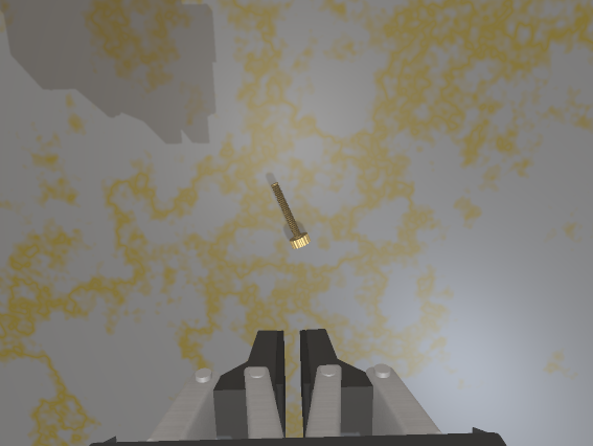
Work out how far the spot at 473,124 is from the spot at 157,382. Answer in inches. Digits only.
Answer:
10
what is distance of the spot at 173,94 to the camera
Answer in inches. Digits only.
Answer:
9.6
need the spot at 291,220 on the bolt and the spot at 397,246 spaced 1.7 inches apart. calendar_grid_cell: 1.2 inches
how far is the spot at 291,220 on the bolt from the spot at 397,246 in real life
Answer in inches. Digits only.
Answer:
2.7
